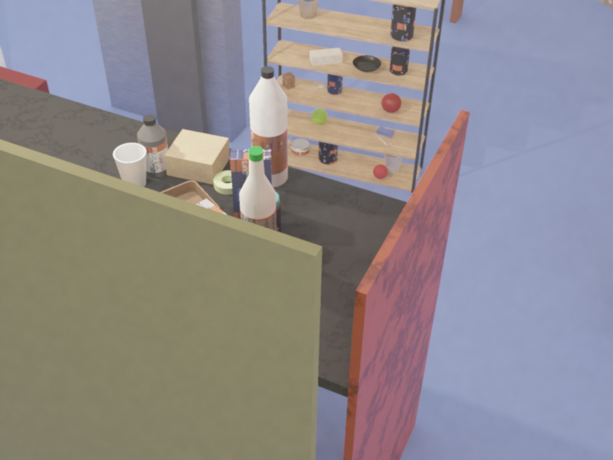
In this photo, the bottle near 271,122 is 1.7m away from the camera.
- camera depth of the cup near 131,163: 1.7m
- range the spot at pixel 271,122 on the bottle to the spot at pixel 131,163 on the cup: 0.3m
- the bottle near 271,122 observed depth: 1.7m
